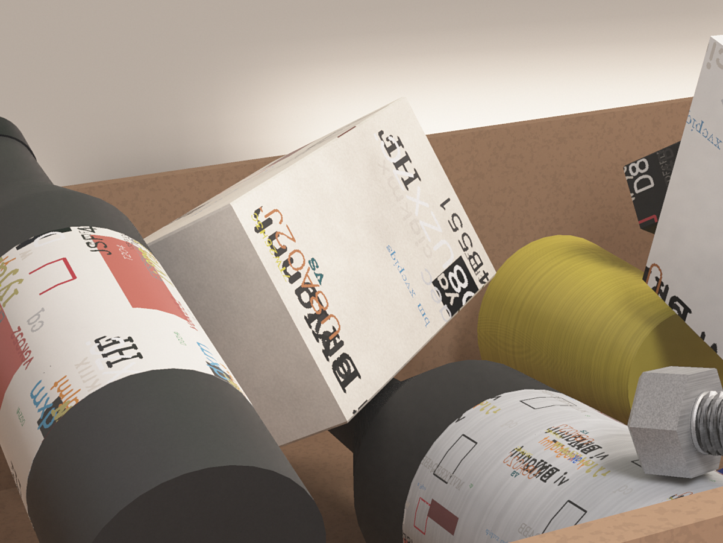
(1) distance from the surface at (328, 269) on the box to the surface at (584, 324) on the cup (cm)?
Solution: 14.5
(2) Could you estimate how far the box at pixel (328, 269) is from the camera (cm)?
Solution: 46.8
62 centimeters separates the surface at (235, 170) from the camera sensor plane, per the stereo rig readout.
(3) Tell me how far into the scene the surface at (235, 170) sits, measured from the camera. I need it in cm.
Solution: 62
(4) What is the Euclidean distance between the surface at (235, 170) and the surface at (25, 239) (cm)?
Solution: 21.7
